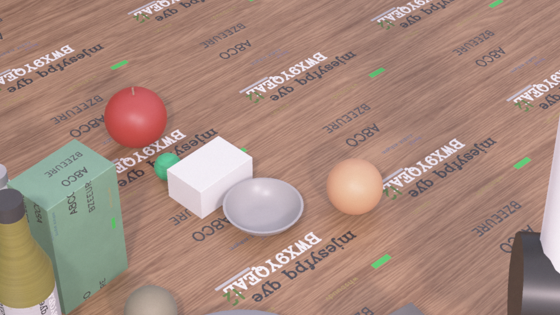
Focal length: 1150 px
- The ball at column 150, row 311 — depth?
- About 1187 mm
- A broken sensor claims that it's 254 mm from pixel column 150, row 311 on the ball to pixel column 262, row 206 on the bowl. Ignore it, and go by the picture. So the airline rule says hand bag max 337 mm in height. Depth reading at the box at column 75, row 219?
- About 1187 mm
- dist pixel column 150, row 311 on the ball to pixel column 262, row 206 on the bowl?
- About 239 mm
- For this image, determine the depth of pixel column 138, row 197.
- About 1389 mm
